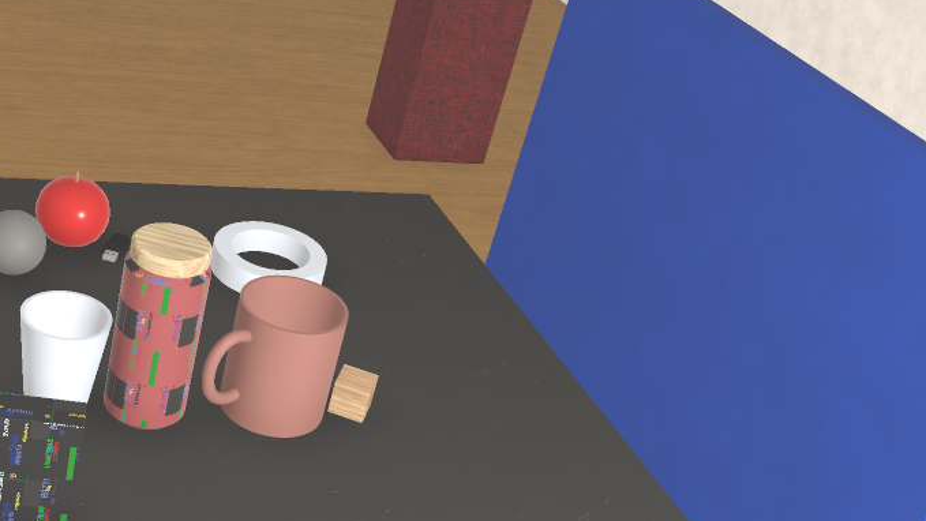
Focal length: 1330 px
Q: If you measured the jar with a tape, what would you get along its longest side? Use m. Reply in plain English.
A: around 0.159 m
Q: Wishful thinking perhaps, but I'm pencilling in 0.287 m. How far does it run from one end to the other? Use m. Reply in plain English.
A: Around 0.159 m, longest side.
